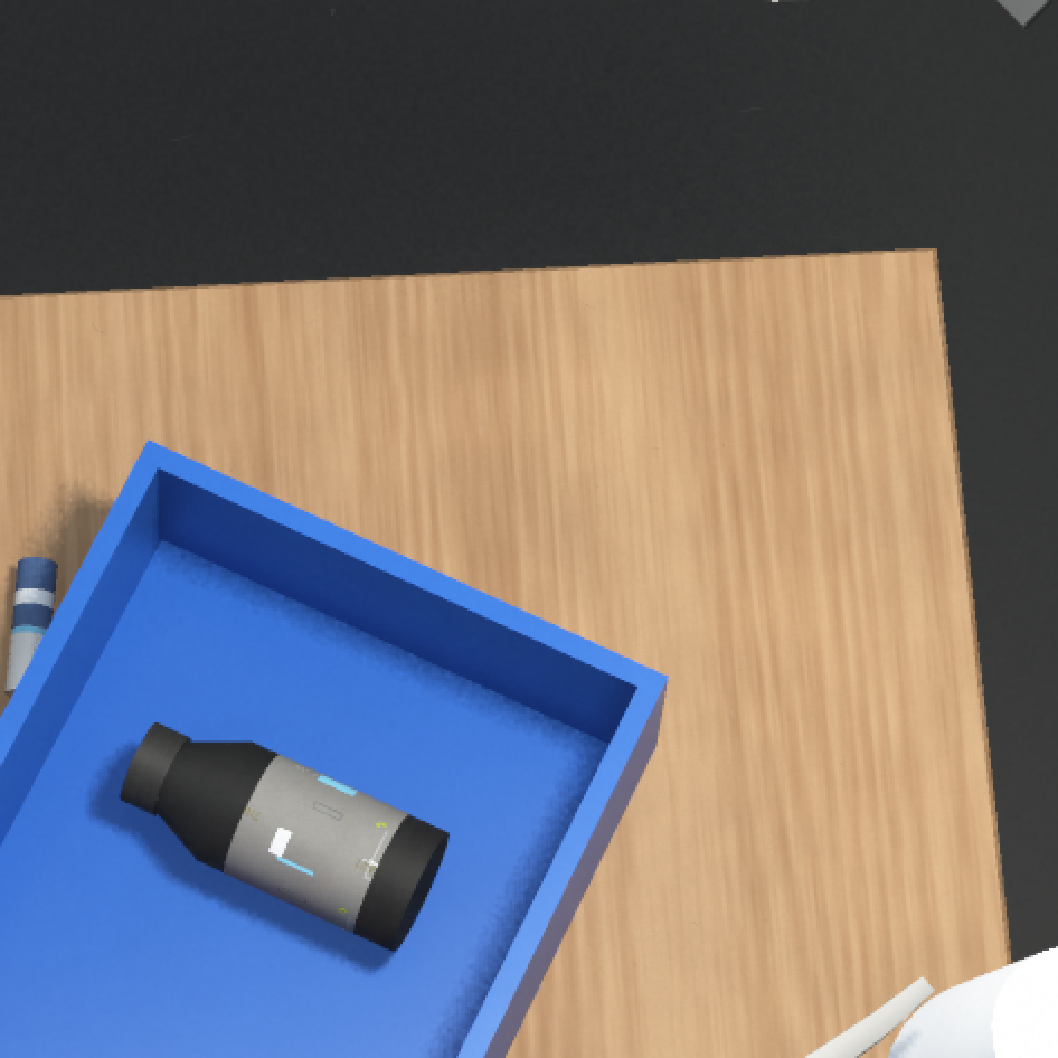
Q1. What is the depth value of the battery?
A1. 2.23 m.

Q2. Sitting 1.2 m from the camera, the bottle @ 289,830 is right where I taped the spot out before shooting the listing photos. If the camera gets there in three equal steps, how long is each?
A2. 0.4 m.

